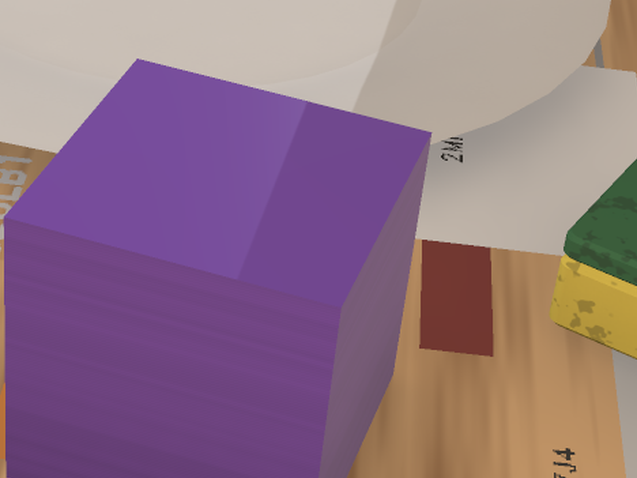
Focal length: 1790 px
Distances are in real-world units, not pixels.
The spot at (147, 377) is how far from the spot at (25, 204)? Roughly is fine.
0.04 m
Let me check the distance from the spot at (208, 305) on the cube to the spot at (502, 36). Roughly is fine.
0.2 m
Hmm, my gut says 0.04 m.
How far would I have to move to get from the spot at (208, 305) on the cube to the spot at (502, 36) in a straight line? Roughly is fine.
0.2 m
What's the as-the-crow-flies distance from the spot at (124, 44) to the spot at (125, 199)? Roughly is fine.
0.17 m
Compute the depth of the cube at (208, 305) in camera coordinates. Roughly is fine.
0.31 m
